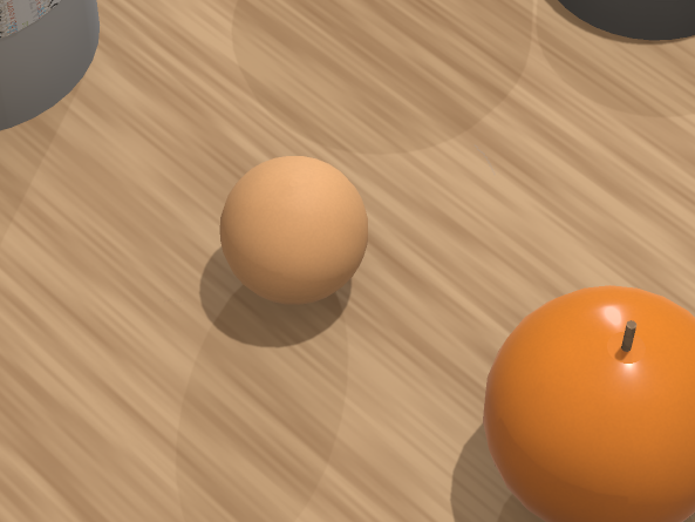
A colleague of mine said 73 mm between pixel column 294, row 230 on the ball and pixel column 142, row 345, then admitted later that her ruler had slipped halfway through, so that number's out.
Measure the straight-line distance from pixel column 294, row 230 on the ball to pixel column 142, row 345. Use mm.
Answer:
60
